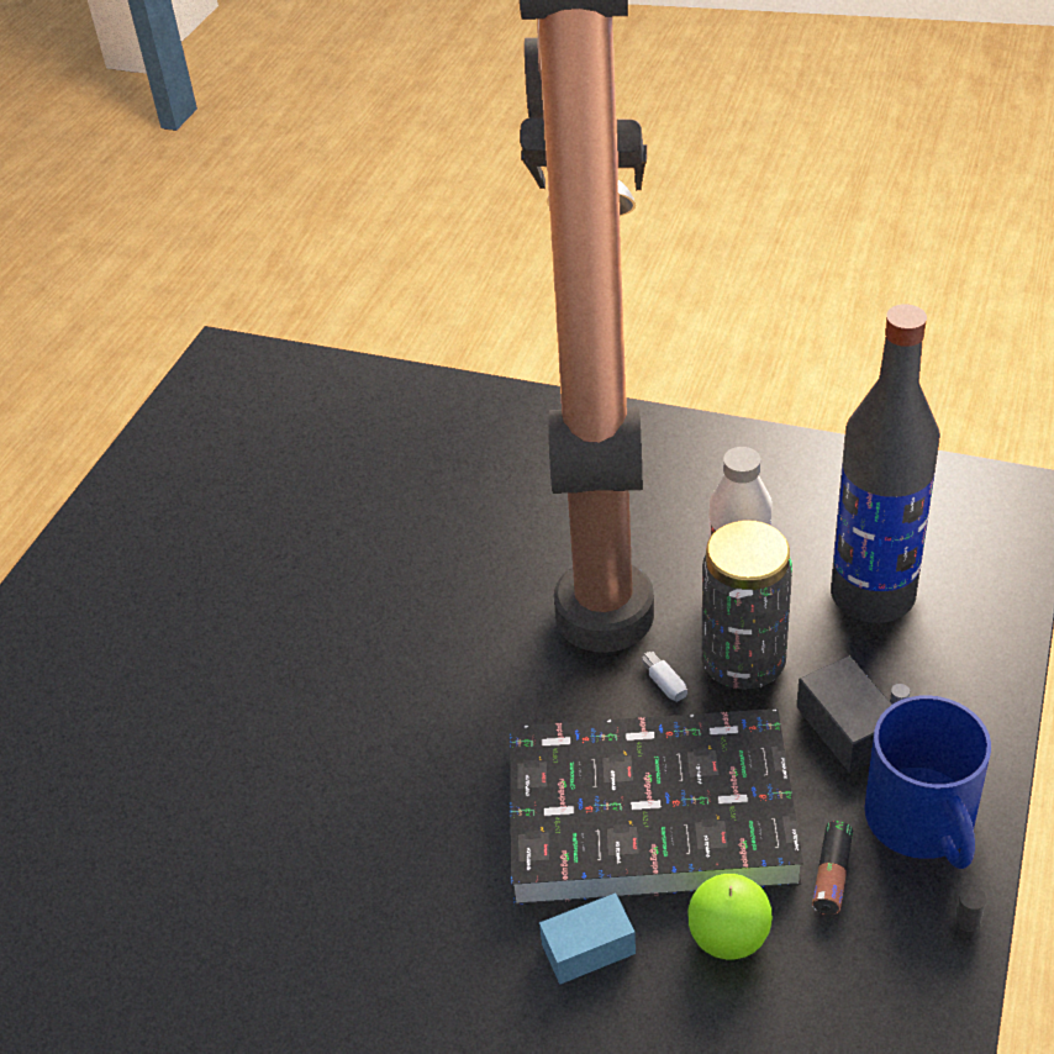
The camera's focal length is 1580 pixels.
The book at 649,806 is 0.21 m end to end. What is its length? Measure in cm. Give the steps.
Actual span ≈ 21.0 cm (as stated)
No estimate is needed, so the answer is 21.0 cm.
